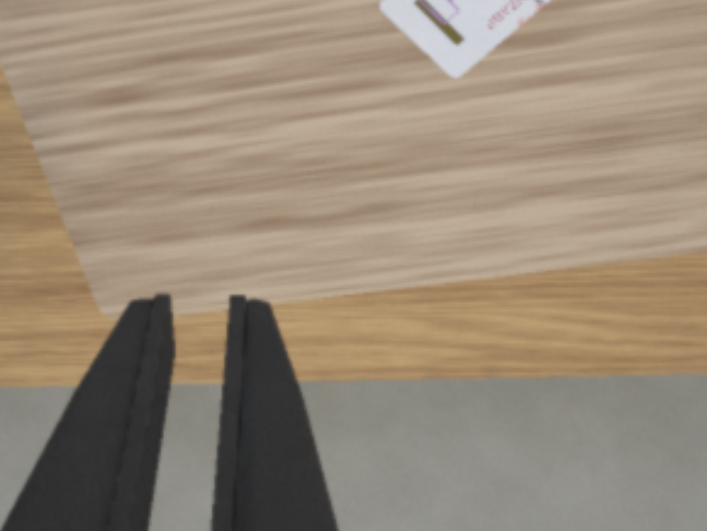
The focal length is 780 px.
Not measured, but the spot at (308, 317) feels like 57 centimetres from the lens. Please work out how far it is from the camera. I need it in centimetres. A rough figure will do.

about 46 centimetres

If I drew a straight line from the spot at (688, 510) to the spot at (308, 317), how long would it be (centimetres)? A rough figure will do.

about 45 centimetres

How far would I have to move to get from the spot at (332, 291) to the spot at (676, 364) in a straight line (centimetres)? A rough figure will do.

about 22 centimetres

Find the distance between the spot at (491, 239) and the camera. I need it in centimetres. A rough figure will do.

about 43 centimetres

